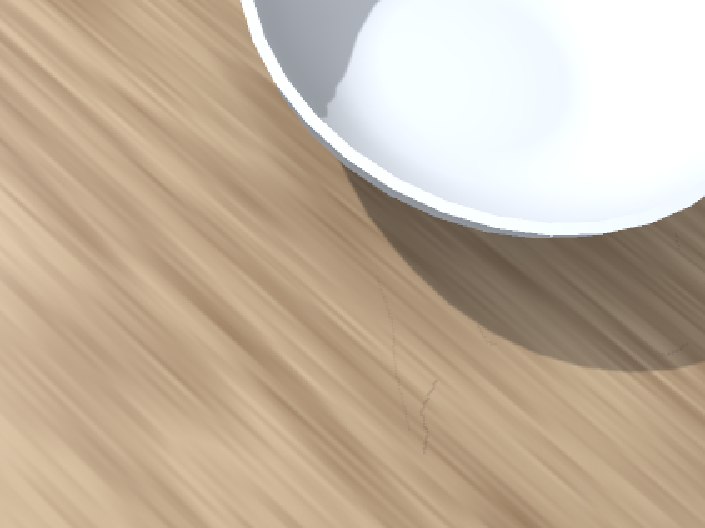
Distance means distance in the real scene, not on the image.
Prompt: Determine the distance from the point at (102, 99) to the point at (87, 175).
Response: My estimate is 24 millimeters.

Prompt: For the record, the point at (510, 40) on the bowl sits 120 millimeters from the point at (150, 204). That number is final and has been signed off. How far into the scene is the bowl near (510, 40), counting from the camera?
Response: It's 235 millimeters away.

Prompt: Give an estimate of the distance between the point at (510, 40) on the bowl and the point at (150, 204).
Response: 120 millimeters, as you mentioned.

